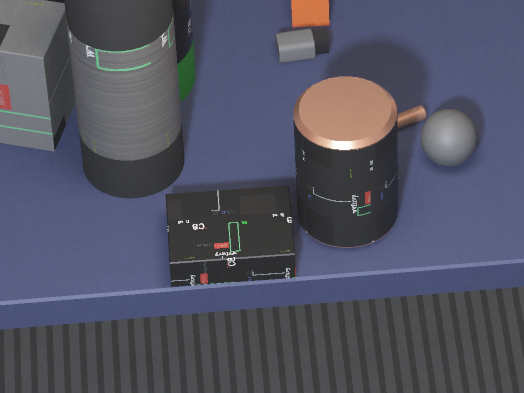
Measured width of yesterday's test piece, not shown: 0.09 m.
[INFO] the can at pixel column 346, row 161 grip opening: 0.07 m
